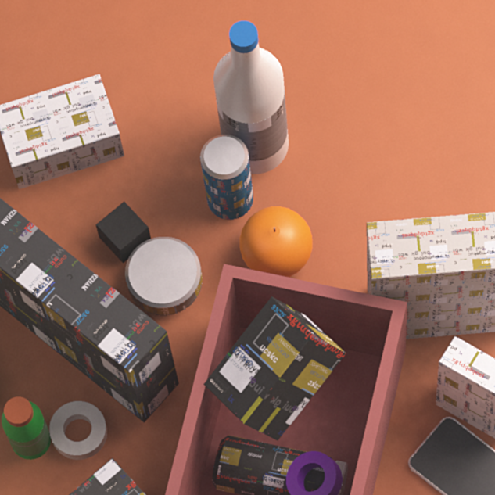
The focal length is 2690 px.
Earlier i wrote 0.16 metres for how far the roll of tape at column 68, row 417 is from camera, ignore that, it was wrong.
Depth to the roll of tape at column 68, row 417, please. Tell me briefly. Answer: 2.97 metres or so.
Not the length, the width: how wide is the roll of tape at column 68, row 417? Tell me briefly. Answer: roughly 0.06 metres
